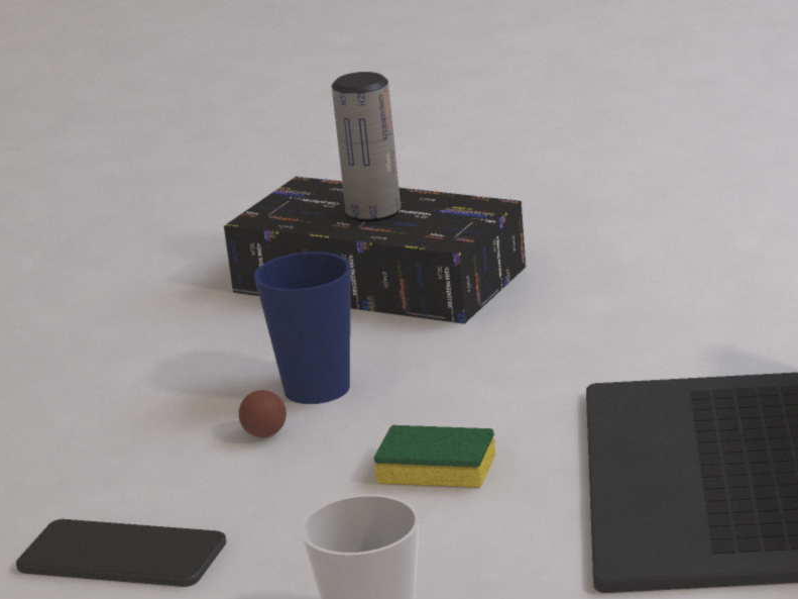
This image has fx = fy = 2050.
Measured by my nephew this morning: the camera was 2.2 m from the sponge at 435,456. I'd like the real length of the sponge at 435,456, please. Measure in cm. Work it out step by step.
Depth = 220.0 cm (from the question)
Endpoints: (375, 453), (493, 458)
Size in the image = sqrt((493 - 375)**2 + (458 - 453)**2) = 118 px
Physical size = depth * size in the image / focal length = 220.0 * 118 / 2050 = 12.7 cm
